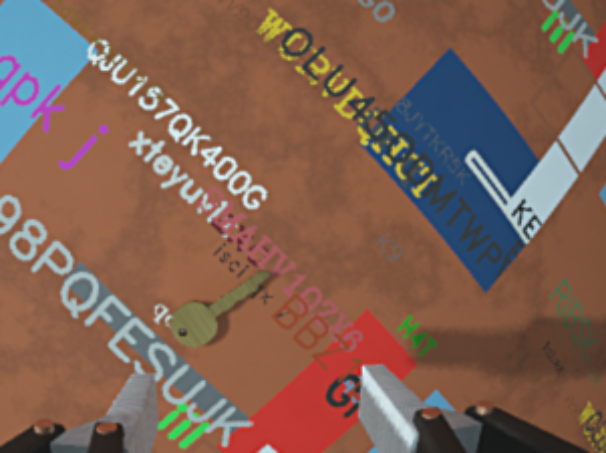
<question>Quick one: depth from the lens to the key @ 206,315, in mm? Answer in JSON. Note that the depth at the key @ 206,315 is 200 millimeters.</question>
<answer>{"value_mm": 200}</answer>
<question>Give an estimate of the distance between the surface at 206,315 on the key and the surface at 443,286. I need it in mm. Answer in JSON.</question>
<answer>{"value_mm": 116}</answer>
